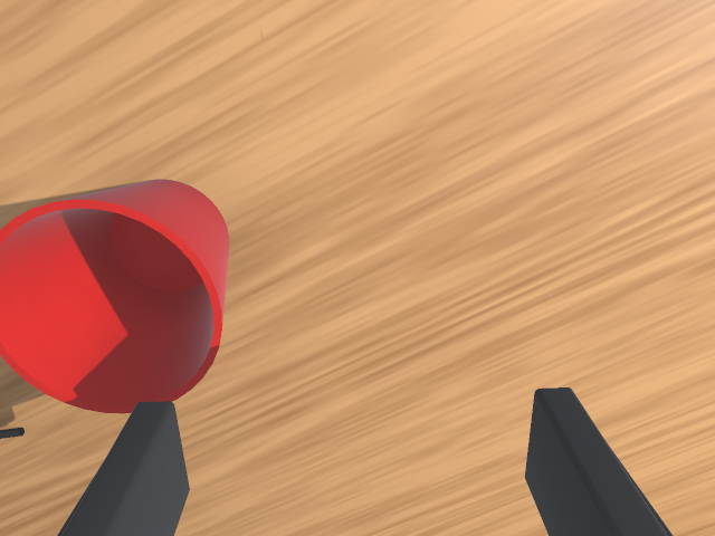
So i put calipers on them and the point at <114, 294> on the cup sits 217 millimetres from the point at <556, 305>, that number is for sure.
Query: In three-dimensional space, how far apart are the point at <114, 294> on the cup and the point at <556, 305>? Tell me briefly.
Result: I get 217 millimetres.
